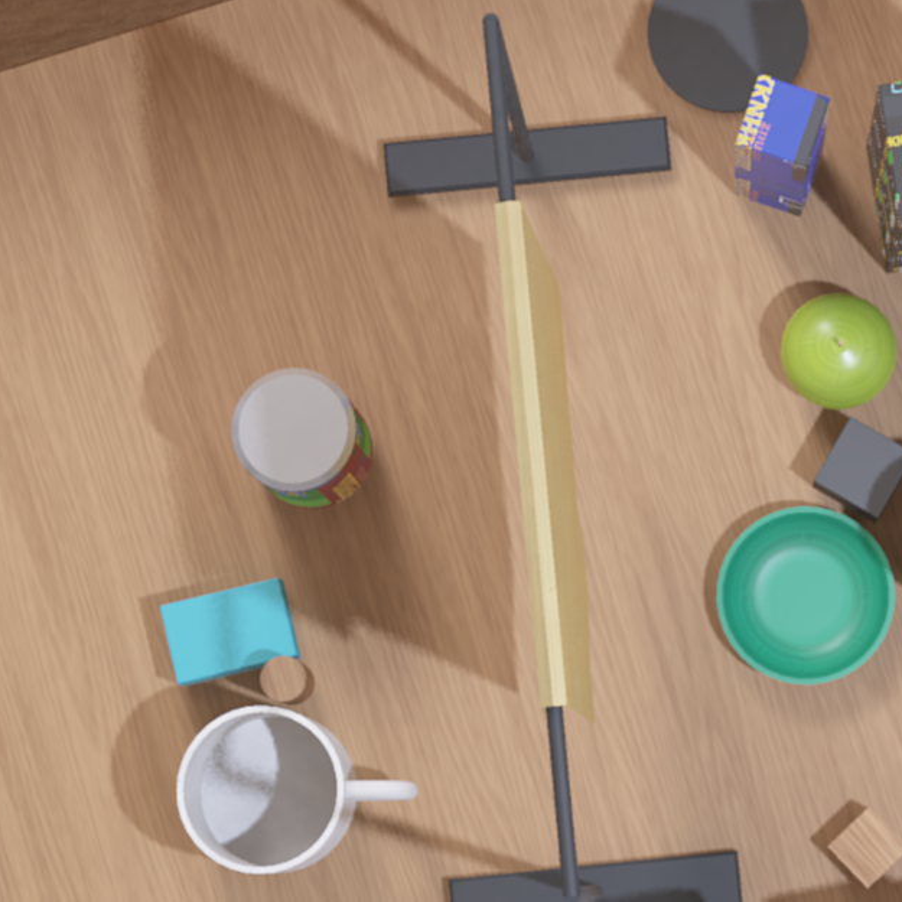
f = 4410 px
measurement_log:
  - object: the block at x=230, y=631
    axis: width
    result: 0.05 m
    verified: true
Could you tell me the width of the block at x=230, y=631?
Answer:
0.05 m.
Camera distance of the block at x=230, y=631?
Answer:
About 2.73 m.
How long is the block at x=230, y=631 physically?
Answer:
About 0.08 m.
